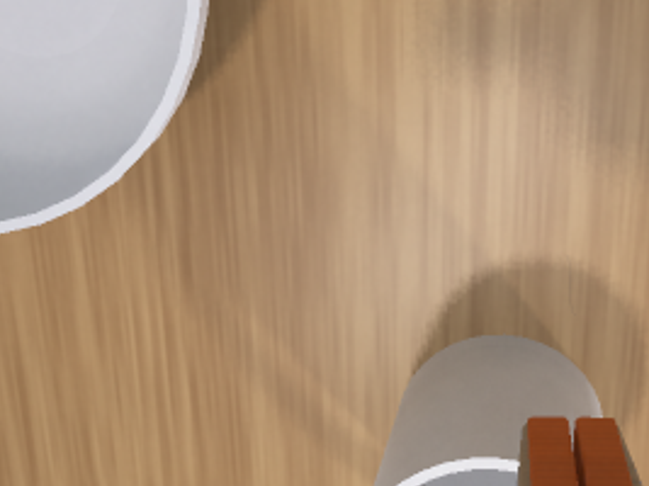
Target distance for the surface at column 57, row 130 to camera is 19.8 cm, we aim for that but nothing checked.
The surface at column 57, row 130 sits 26.2 cm from the camera.
